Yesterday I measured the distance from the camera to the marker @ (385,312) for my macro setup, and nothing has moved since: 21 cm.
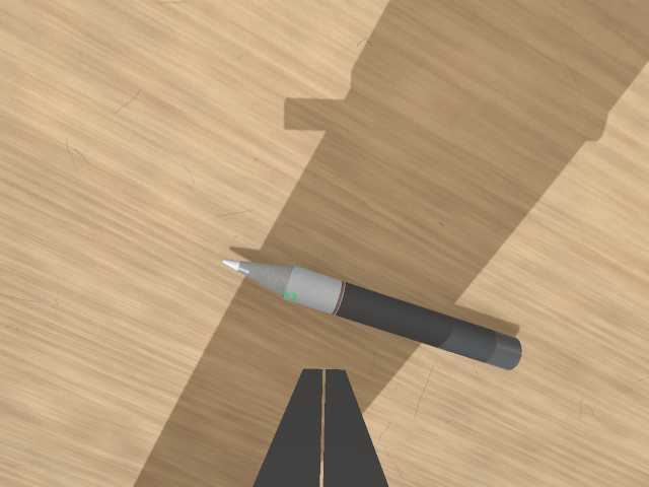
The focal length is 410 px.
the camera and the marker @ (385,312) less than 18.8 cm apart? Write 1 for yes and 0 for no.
0
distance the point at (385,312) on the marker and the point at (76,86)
Roughly 18.3 cm.
